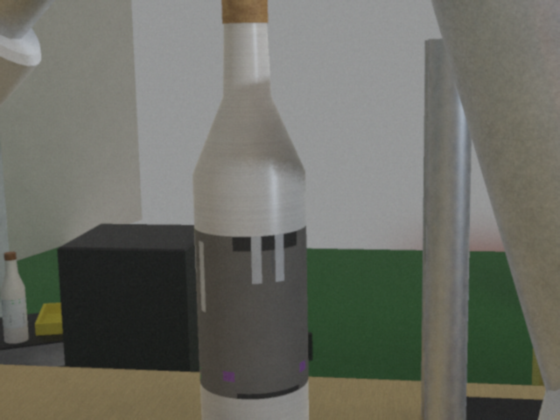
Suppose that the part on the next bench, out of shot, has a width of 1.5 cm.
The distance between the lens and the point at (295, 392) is 59.4 cm.
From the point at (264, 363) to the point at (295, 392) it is 3.4 cm.
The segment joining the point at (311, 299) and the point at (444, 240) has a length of 371.9 cm.
